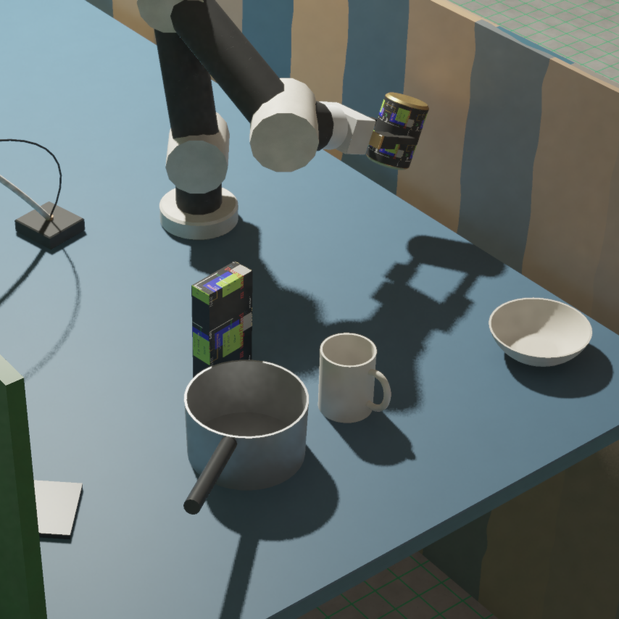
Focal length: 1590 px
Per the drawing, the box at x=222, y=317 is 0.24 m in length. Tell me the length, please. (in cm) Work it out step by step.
Real size: about 24.0 cm (your figure)
So the length is 24.0 cm.
